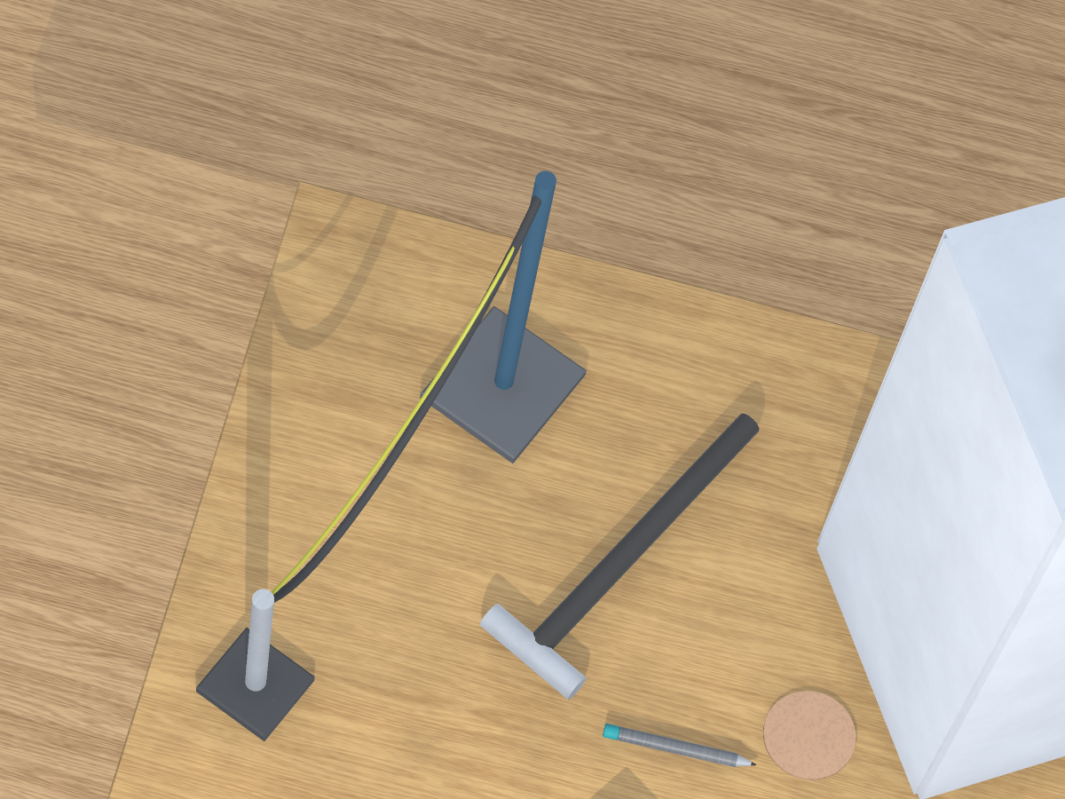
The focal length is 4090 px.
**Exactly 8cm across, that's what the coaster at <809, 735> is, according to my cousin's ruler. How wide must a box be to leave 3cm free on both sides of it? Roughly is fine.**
14cm

